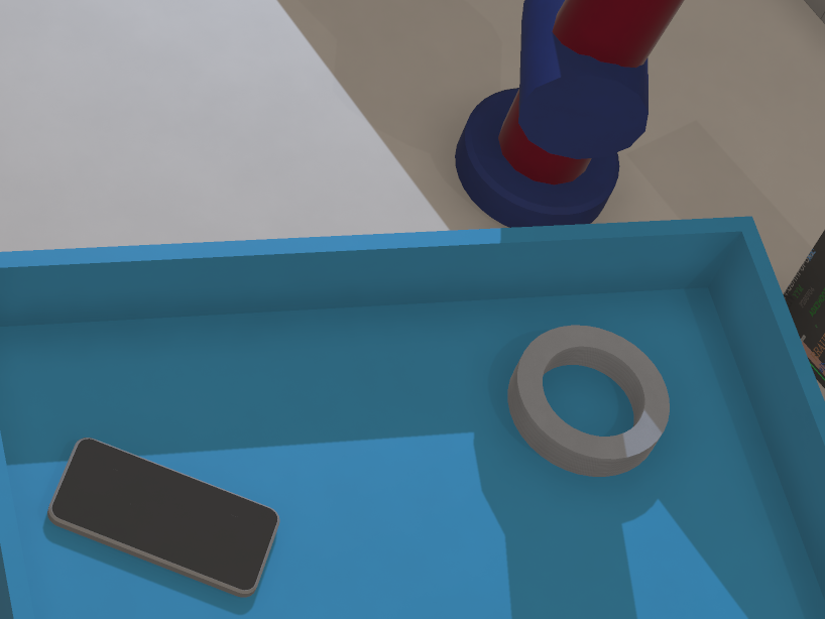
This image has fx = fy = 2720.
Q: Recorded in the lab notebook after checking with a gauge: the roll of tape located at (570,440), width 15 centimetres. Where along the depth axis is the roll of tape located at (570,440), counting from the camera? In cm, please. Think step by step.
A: True size = 15.0 cm (your figure)
Edge pixels: (516, 365), (660, 436)
Size in pixels = √((660 − 516)² + (436 − 365)²) = 161 px
Distance = focal length × true size ÷ size in pixels = 2720 × 15.0 ÷ 161 = 253.4 cm
